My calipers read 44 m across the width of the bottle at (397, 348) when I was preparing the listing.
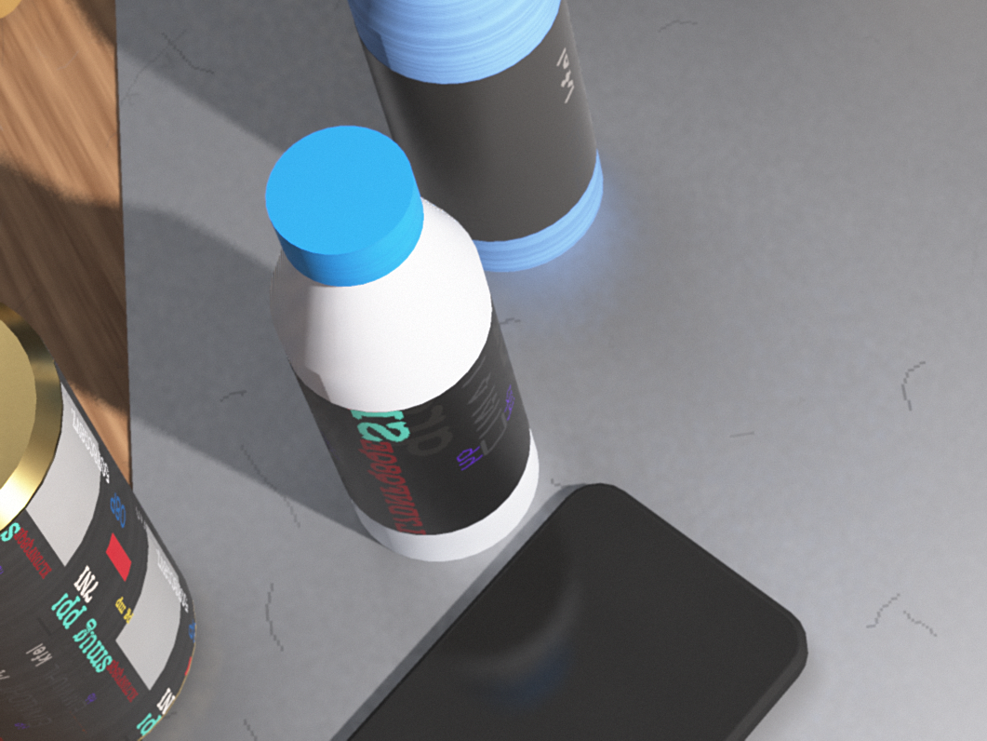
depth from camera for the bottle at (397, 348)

It's 589 millimetres away.

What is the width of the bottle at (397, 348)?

That 44 m doesn't fit this picture. I'd estimate 44 millimetres.

